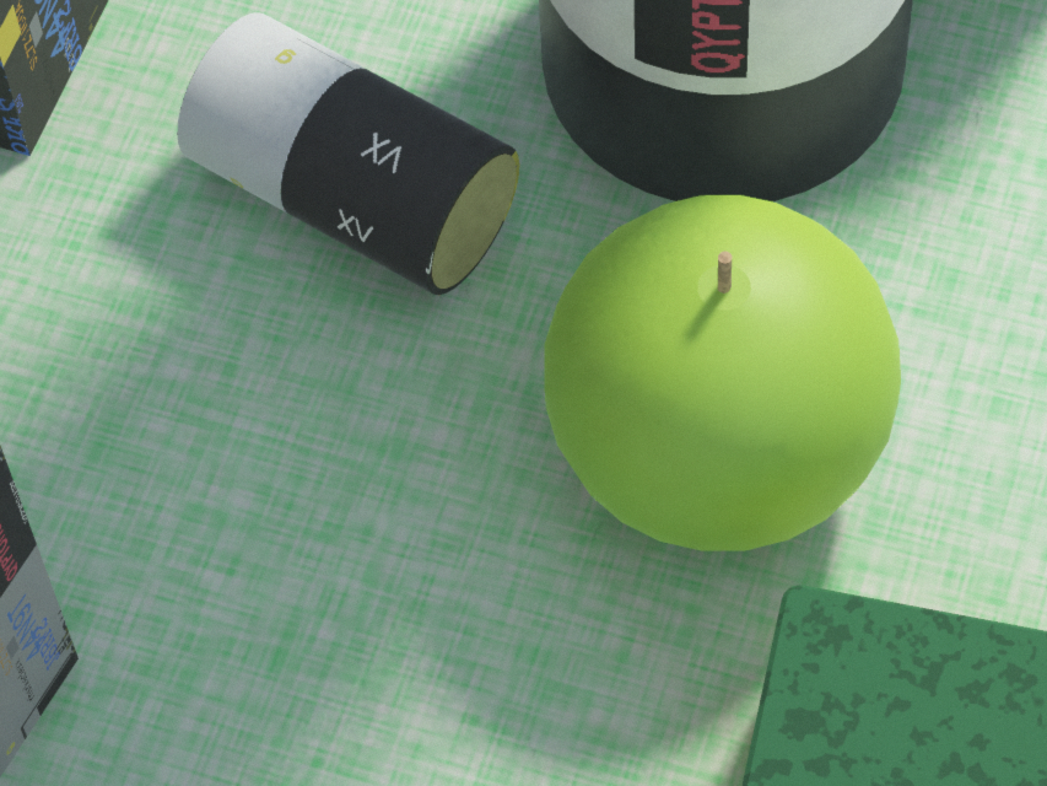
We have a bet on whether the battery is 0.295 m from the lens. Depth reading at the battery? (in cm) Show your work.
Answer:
Actual span ≈ 3.2 cm
Opposite edges: (307, 223), (386, 80)
Span in the image = √((386 − 307)² + (223 − 80)²) = 163 px
Focal length ≈ 3290 px
Distance = focal length × actual span ÷ span in the image = 3290 × 3.2 ÷ 163 = 64.6 cm
